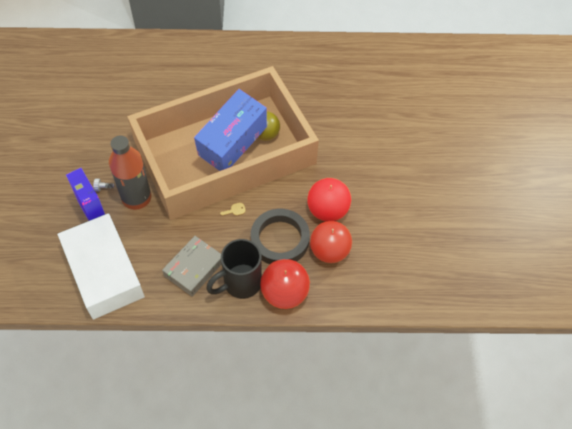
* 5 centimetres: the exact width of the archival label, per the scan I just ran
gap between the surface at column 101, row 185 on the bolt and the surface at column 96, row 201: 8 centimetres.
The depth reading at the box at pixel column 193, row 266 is 94 centimetres.
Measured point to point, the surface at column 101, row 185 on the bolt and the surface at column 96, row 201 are 8 centimetres apart.
